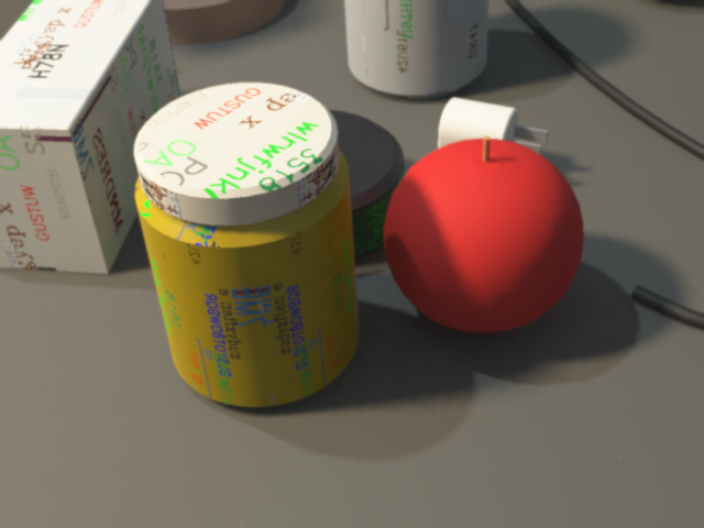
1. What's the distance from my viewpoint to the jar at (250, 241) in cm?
34
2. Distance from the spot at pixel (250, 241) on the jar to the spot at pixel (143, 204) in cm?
4
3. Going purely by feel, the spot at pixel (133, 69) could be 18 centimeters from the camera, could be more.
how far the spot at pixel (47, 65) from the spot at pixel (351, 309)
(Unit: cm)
18
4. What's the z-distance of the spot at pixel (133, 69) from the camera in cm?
48
